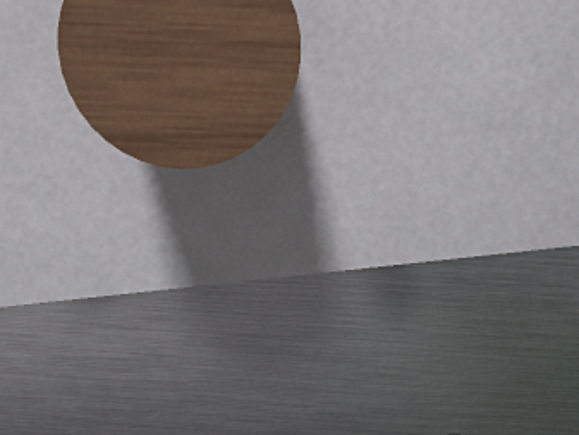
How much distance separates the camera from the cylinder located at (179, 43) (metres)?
0.069 metres
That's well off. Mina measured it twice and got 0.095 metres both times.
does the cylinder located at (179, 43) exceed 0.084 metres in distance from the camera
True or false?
true
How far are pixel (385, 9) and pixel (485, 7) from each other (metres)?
0.022 metres
